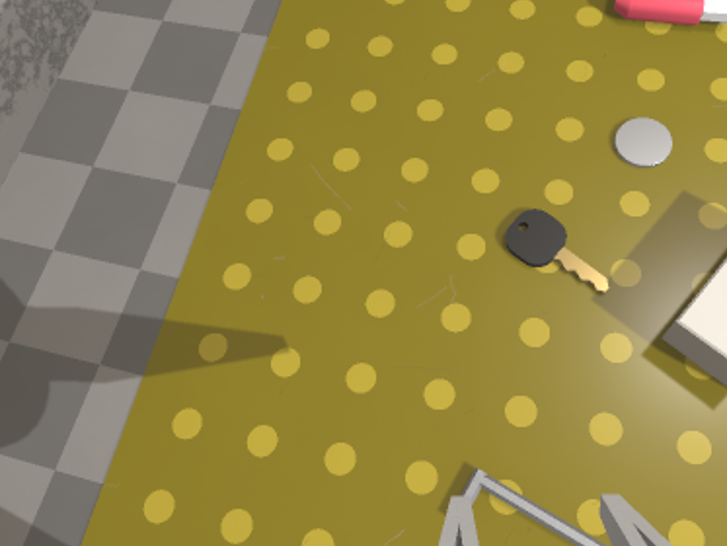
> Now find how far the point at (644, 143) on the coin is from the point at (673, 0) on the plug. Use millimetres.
about 67 millimeters
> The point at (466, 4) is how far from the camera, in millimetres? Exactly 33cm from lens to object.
330 millimeters
